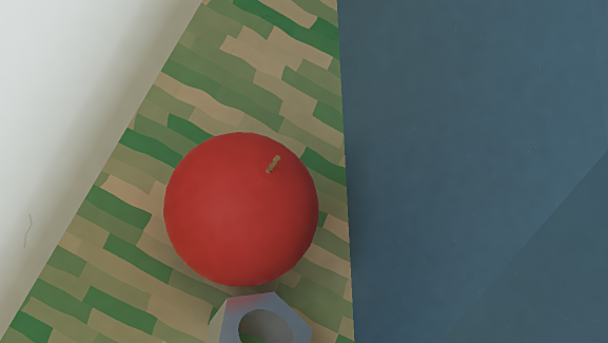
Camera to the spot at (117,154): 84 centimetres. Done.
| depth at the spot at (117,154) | 84 centimetres |
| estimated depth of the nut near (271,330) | 81.7 centimetres |
